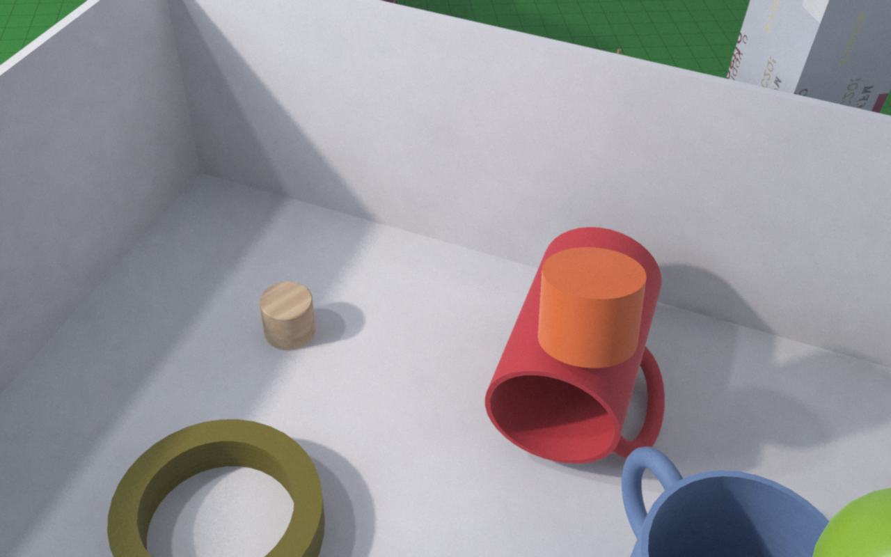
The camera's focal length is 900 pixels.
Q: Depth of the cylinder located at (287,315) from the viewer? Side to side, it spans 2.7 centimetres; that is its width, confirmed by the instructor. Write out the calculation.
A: Real span ≈ 2.7 cm (from the question)
Endpoints: (262, 318), (313, 313)
Apparent span = sqrt((313 - 262)^2 + (318 - 313)^2) = 51 px
Distance from the camera = focal length * real span / apparent span = 900 * 2.7 / 51 = 47.6 cm
